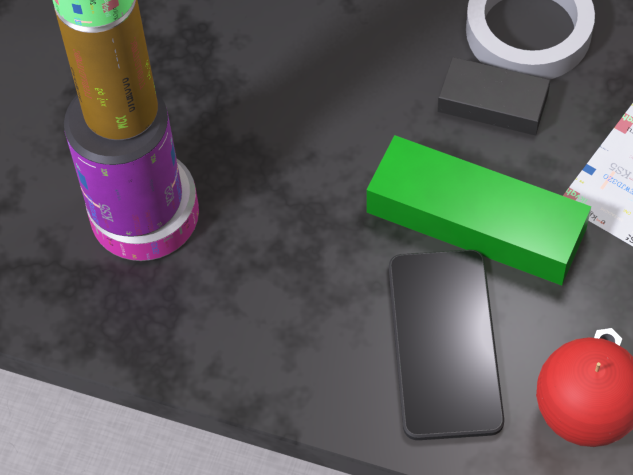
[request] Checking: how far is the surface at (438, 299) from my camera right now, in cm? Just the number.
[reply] 127.1
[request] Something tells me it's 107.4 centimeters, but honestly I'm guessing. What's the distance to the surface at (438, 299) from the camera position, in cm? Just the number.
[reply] 127.1
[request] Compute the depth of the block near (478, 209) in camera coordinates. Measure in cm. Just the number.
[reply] 127.9
